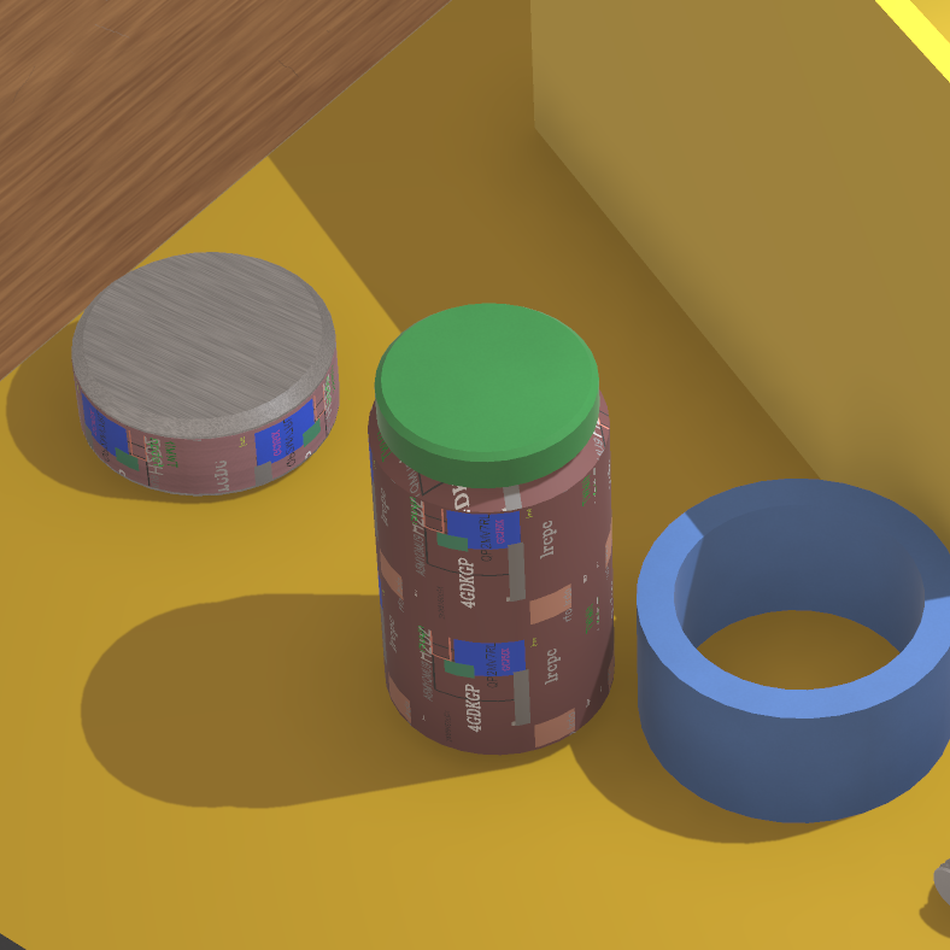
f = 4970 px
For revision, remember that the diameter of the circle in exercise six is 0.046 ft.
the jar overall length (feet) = 0.5
